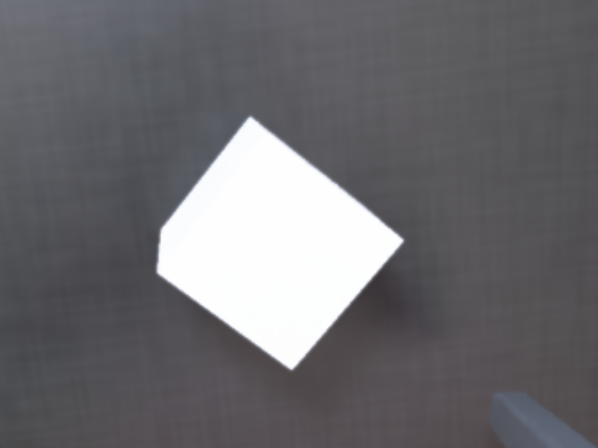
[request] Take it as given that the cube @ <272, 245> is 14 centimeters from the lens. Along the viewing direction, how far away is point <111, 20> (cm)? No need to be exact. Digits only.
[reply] 16
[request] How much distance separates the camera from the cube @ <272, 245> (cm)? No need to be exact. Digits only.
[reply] 14
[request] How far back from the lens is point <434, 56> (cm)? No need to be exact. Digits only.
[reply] 17
